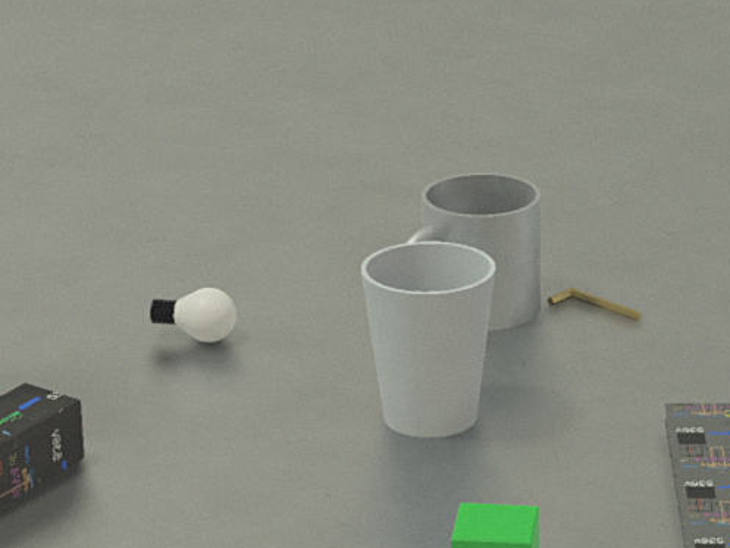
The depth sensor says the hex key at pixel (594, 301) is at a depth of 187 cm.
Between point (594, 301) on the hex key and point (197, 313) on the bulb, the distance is 25 cm.
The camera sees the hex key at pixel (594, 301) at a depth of 187 cm.
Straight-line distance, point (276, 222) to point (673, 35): 47 cm.
